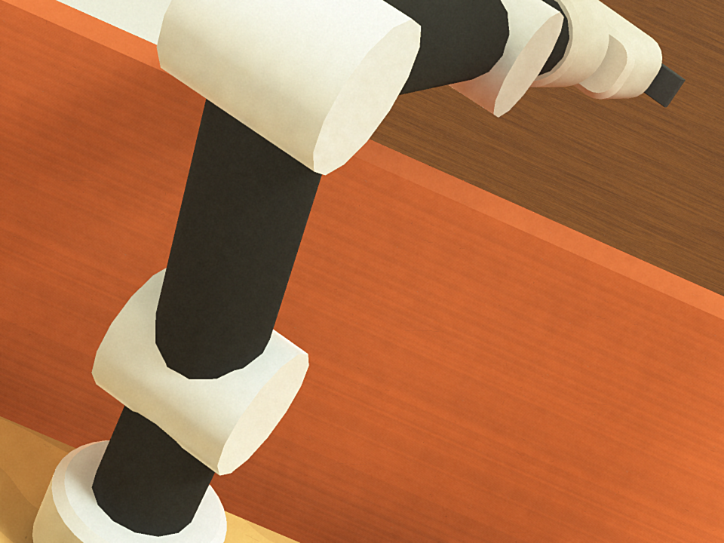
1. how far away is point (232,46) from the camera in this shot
0.522 m
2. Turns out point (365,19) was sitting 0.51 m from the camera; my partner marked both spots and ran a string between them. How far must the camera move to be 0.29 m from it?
0.22 m
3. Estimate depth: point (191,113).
0.703 m
